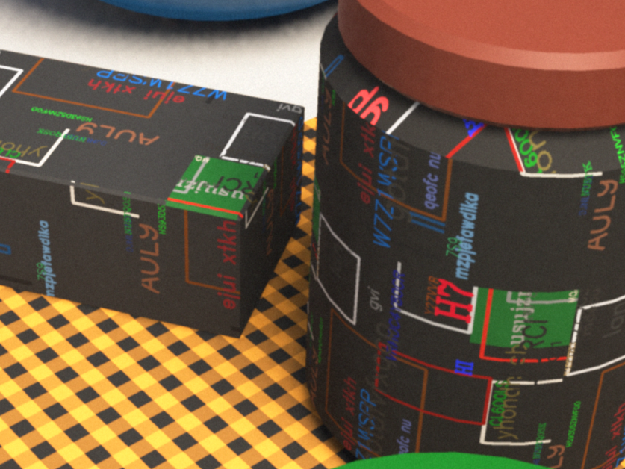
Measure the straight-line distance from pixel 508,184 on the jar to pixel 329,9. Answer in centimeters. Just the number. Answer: 23.3
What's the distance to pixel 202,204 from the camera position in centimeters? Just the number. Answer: 31.2
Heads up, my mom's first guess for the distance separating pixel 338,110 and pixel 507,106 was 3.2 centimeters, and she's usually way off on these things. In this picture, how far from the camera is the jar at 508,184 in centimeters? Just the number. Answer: 23.9
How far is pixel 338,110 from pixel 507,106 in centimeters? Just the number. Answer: 3.5
